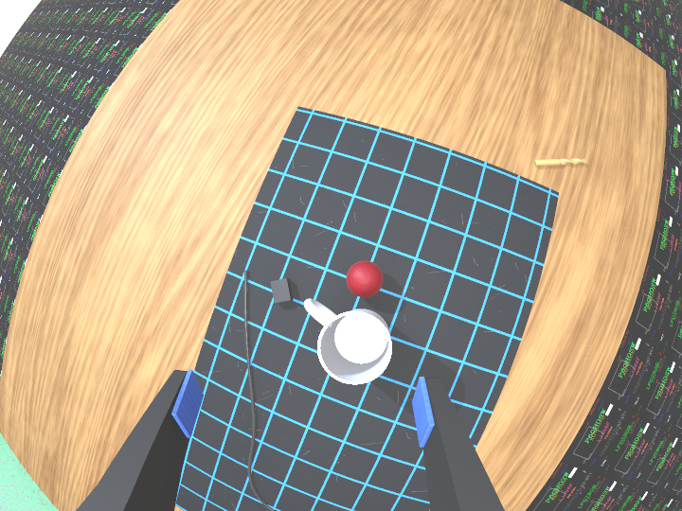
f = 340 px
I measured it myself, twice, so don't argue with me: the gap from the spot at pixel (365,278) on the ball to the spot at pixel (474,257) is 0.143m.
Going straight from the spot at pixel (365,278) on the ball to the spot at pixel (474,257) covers 0.143m.
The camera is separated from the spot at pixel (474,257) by 0.396m.
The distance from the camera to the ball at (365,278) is 0.366m.
